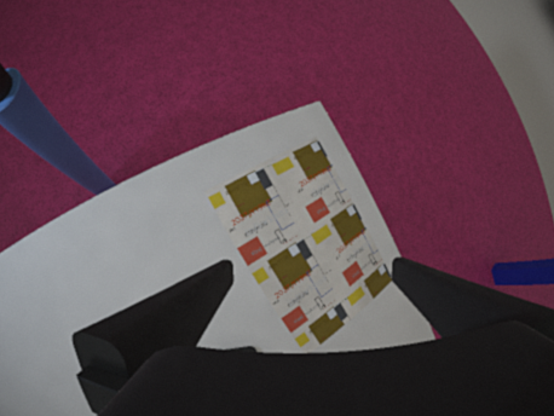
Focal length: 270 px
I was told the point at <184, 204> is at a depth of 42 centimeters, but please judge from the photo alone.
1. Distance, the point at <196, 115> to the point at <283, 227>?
103.6 centimeters
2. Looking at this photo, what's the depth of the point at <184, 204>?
36.3 centimeters
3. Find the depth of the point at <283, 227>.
40.6 centimeters
